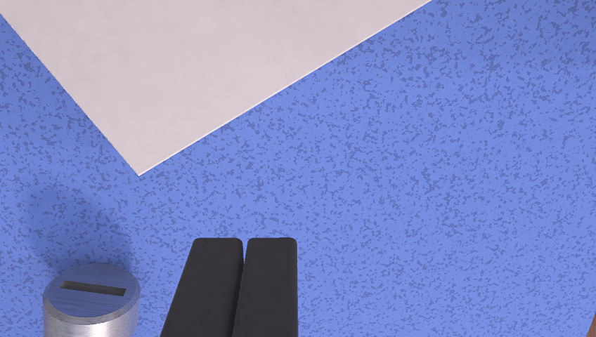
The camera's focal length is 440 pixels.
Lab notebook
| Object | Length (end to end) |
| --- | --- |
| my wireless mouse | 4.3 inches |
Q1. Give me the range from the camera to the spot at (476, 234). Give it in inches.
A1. The camera sees the spot at (476, 234) at a depth of 8.3 inches.

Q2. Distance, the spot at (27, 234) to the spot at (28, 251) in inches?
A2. The straight-line distance between the spot at (27, 234) and the spot at (28, 251) is 0.4 inches.

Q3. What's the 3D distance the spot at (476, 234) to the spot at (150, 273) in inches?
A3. The distance from the spot at (476, 234) to the spot at (150, 273) is 6.2 inches.

